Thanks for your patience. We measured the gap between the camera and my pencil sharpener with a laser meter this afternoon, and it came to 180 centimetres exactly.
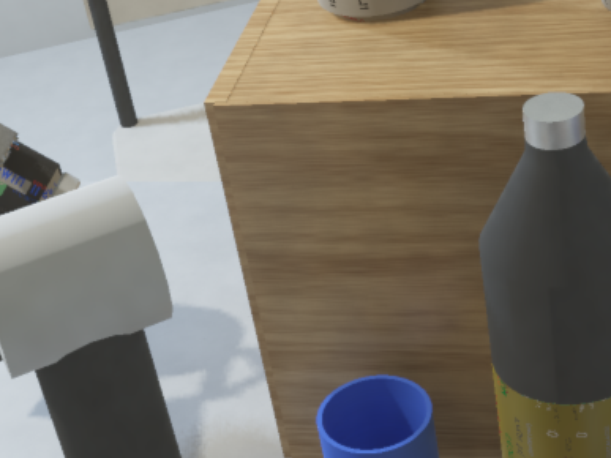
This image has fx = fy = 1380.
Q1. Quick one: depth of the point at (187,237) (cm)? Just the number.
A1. 121.7

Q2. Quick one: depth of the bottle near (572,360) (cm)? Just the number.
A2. 71.4

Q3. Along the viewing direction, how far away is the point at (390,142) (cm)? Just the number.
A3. 79.2

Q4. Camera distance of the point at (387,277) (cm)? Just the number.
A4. 84.8

